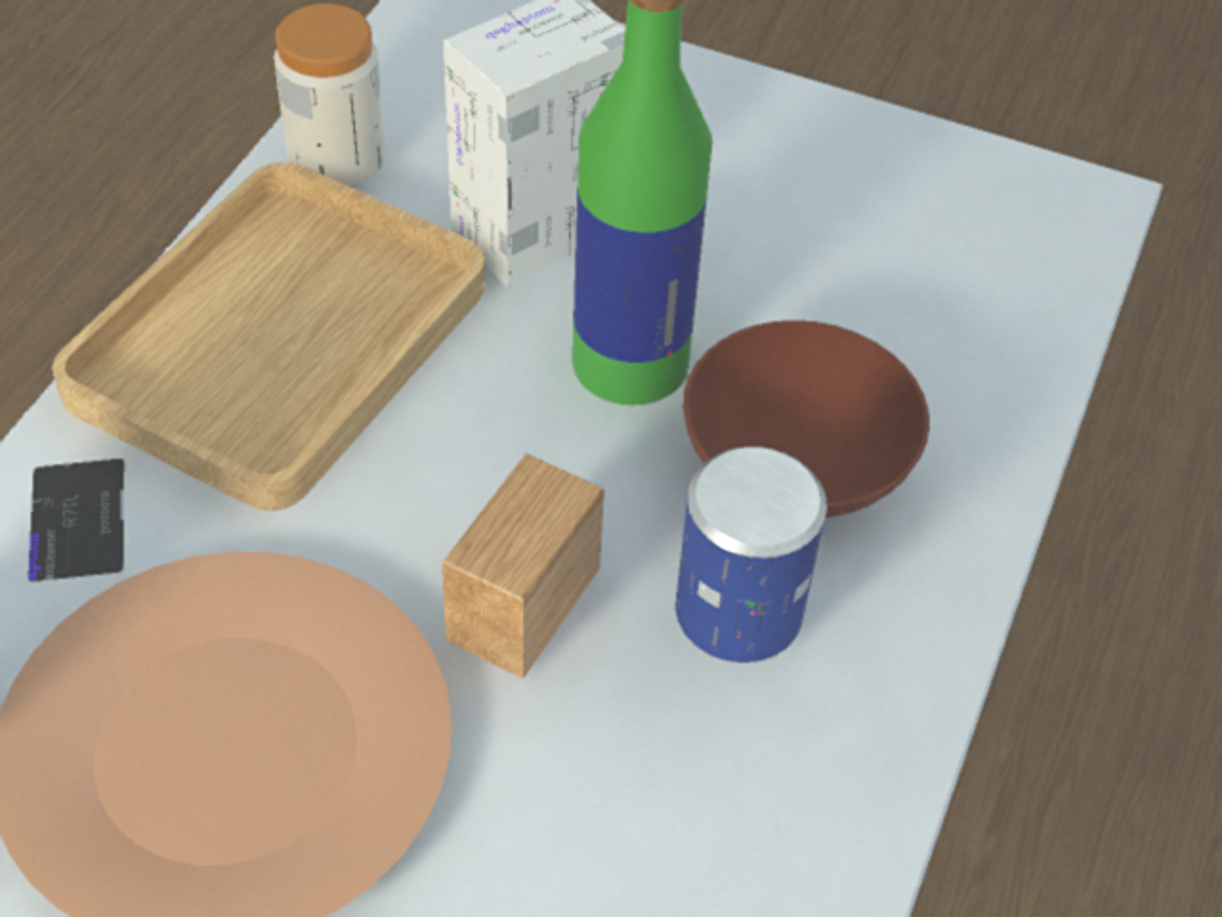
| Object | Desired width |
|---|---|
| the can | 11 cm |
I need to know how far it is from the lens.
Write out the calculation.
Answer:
Real span ≈ 7.1 cm
Endpoints: (682, 542), (813, 568)
Apparent span = √((813 - 682)² + (568 - 542)²) = 134 px
Focal length ≈ 1790 px
Distance = focal length · real span / apparent span = 1790 · 7.1 / 134 = 94.8 cm
